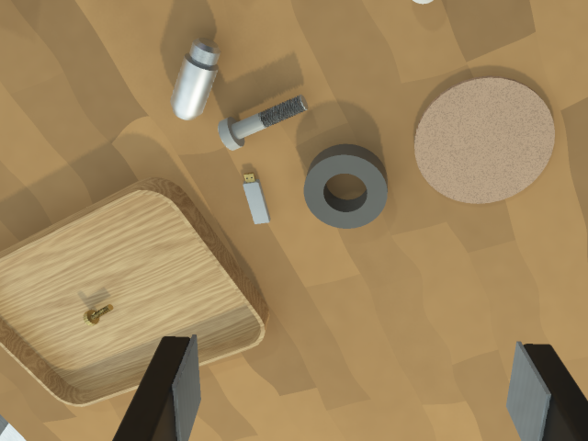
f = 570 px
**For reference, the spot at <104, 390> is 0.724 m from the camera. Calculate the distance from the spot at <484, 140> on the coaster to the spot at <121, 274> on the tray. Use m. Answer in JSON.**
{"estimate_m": 0.403}

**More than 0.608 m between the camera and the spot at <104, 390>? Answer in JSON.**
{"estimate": true}

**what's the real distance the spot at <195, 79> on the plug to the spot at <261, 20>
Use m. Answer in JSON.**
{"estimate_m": 0.073}

